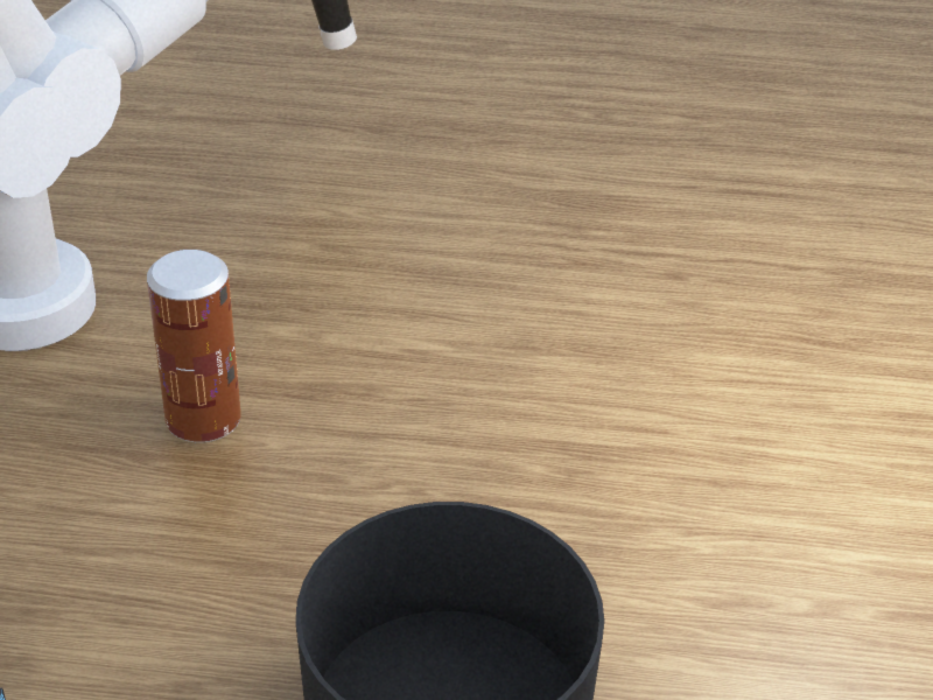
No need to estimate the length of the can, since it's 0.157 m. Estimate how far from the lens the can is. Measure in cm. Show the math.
Actual size = 15.7 cm (from the question)
Endpoints: (184, 249), (205, 441)
Size in pixels = sqrt((205 - 184)^2 + (441 - 249)^2) = 193 px
Focal length ≈ 1610 px
Depth = focal length * actual size / size in pixels = 1610 * 15.7 / 193 = 131.0 cm
